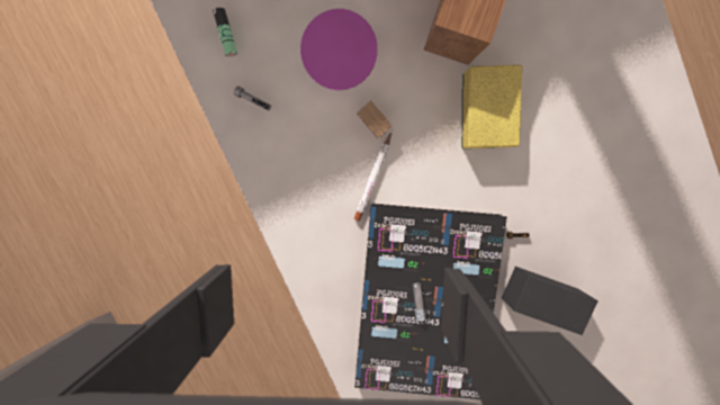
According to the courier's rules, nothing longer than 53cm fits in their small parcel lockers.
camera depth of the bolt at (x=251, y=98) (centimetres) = 39
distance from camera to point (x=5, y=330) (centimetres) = 146
